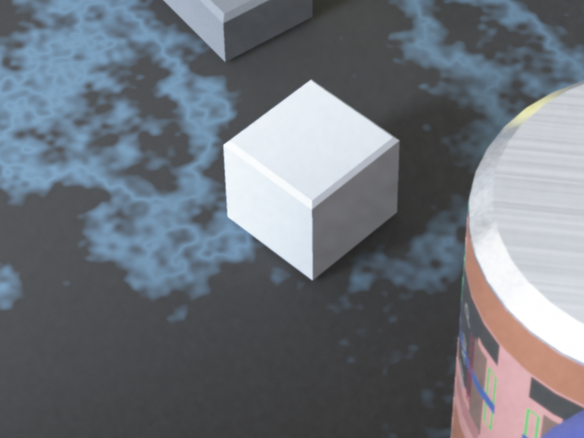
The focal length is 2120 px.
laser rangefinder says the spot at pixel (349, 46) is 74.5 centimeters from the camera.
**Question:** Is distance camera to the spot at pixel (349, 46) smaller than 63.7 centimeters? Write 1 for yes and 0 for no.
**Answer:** 0

